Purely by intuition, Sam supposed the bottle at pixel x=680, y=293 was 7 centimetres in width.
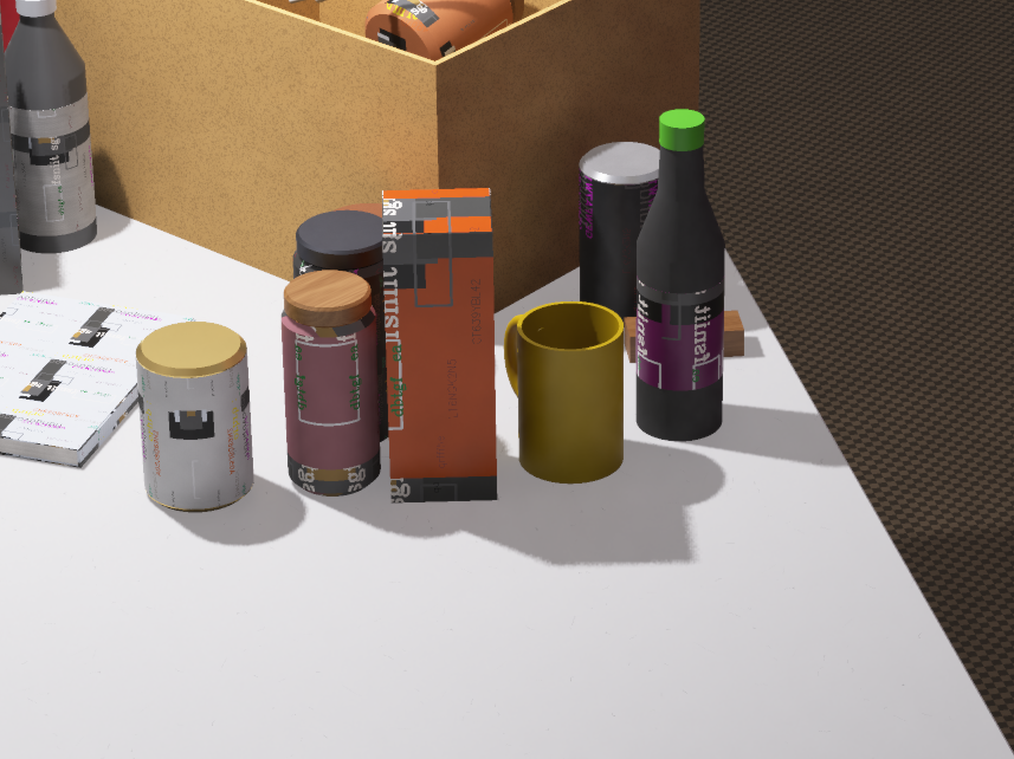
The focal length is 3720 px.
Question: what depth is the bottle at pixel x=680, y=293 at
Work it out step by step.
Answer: Real span ≈ 5.9 cm
Opposite edges: (637, 274), (724, 274)
Apparent span = 724 - 637 = 87 px
Distance from the camera = focal length · real span / apparent span = 3720 · 5.9 / 87 = 252.3 cm
